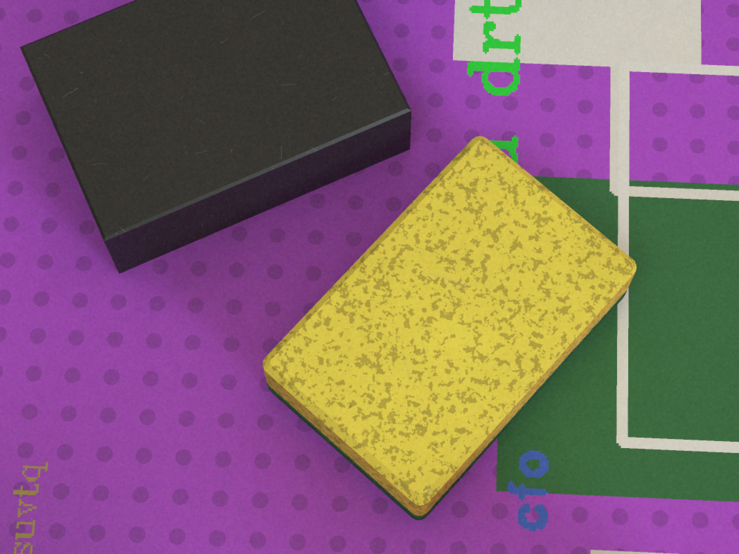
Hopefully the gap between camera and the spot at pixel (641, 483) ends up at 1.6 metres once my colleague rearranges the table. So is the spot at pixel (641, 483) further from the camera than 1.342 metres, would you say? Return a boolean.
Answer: false
